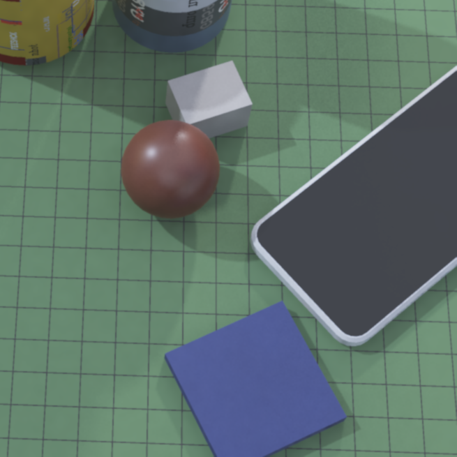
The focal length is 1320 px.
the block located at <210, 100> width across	0.04 meters
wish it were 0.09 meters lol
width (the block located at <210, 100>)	0.04 meters
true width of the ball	0.04 meters
